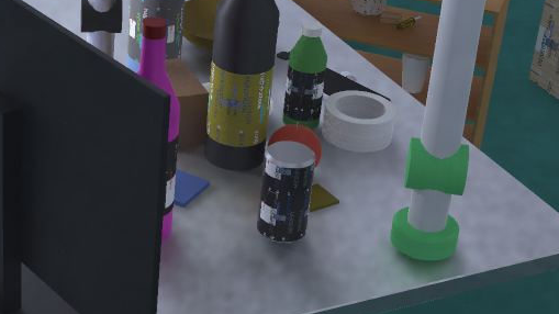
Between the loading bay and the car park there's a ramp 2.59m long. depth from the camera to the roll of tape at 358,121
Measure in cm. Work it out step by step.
Real size ≈ 10.2 cm
Opposite edges: (324, 116), (392, 126)
Apparent size = √((392 - 324)² + (126 - 116)²) = 69 px
Focal length ≈ 1270 px
Depth = focal length · real size / apparent size = 1270 · 10.2 / 69 = 187.7 cm
